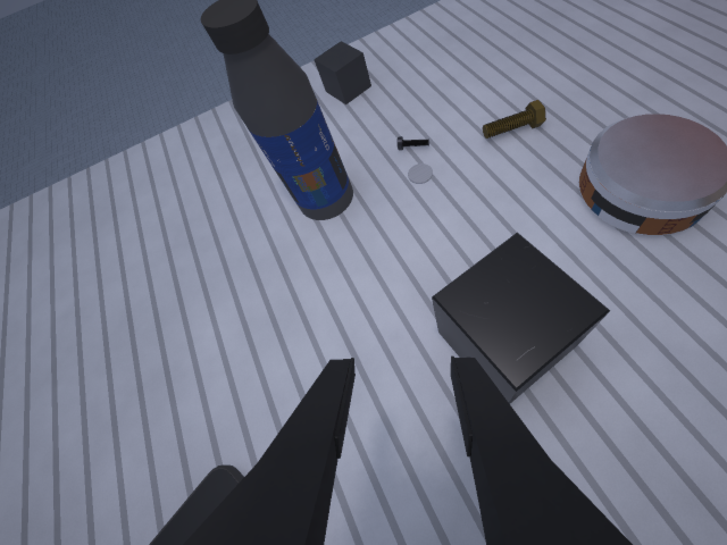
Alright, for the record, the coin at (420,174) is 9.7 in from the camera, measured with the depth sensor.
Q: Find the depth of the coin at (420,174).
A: 9.7 in
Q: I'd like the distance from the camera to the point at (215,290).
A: 9.6 in
